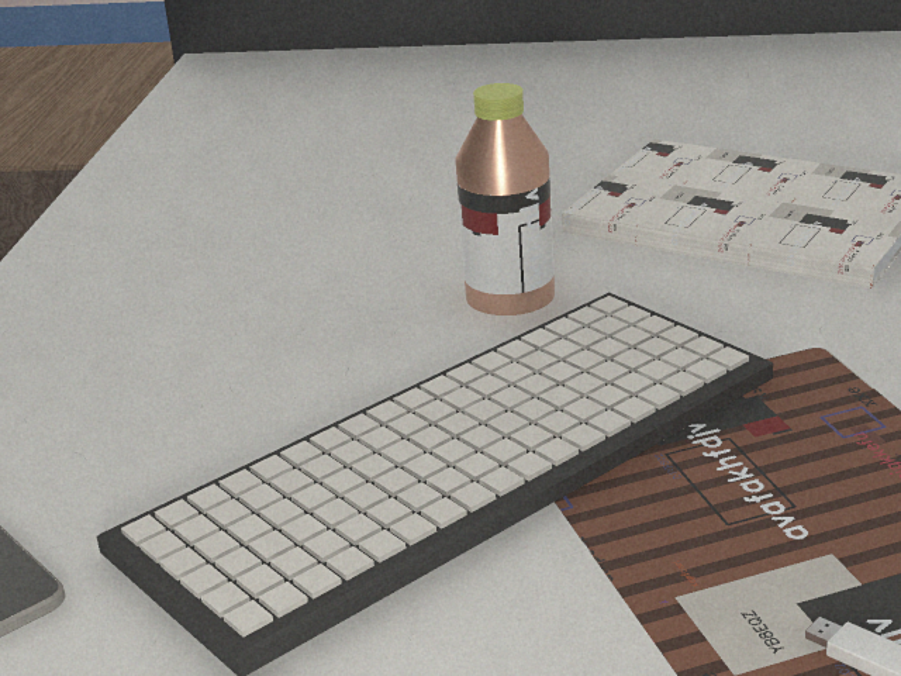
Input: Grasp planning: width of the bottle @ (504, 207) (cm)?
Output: The bottle @ (504, 207): about 5.5cm.
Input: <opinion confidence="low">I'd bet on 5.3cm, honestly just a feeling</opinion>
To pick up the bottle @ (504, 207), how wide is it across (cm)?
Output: Something like 5.5cm.
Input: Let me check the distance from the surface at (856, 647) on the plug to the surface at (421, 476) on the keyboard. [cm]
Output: They're about 23.2cm apart.
